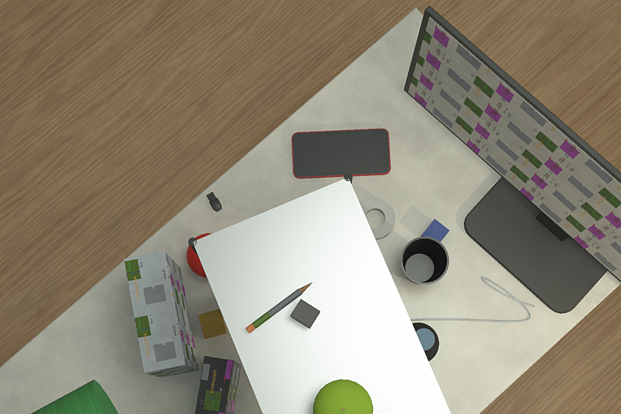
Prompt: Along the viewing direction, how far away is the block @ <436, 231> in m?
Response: 1.93 metres

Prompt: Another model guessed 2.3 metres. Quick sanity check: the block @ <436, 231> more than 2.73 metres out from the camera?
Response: no

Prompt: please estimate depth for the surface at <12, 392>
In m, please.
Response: 1.91 metres

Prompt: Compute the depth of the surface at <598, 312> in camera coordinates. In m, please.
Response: 2.73 metres

